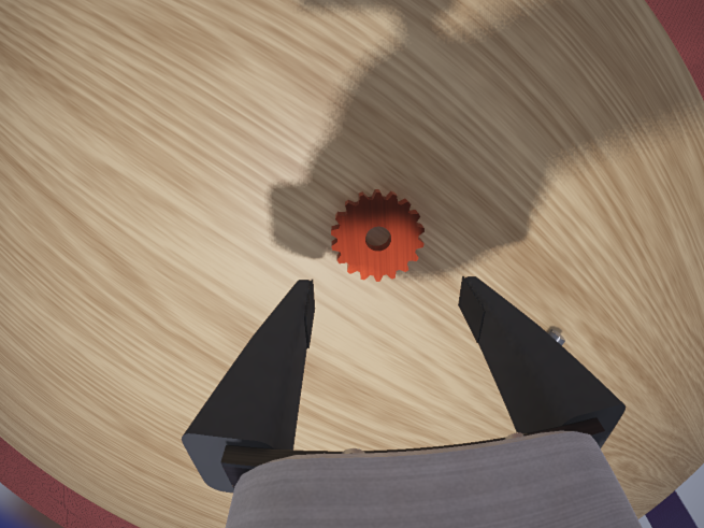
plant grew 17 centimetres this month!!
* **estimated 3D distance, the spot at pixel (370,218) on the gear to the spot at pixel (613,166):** 16.3 centimetres
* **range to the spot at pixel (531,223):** 19.1 centimetres
